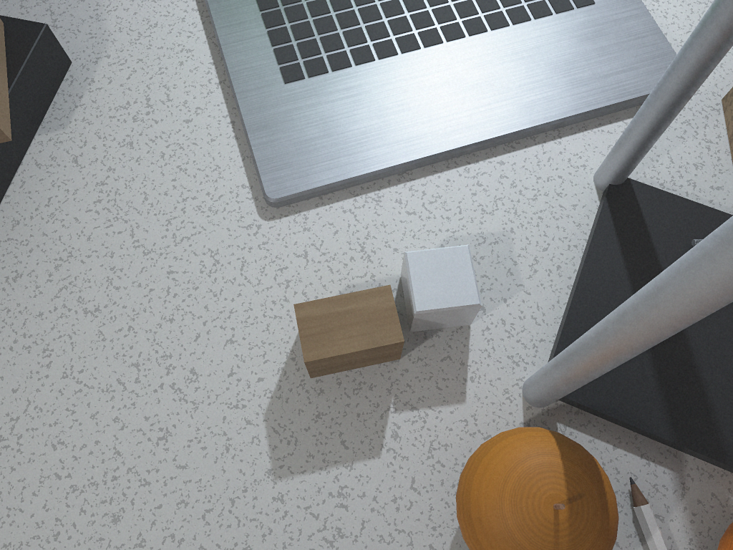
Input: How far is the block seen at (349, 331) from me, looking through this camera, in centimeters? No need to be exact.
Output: 35cm or so.
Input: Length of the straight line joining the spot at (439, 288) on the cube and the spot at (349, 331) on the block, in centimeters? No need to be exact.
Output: Around 6cm.
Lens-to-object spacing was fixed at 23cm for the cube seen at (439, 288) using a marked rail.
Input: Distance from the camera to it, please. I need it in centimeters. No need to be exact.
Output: It's 23cm.
